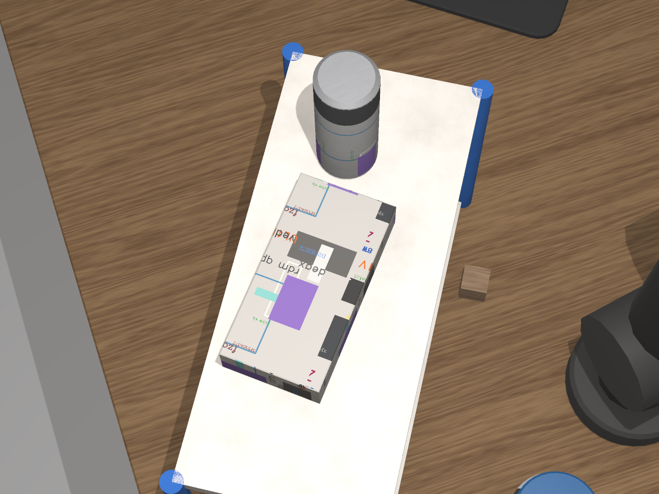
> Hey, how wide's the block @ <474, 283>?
Somewhere near 0.026 meters.
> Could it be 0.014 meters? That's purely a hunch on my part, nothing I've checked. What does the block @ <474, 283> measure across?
Approximately 0.026 meters.
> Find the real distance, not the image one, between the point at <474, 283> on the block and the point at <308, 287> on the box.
Roughly 0.308 meters.
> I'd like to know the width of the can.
Somewhere near 0.052 meters.
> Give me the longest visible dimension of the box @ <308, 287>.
I make the box @ <308, 287> about 0.174 meters.
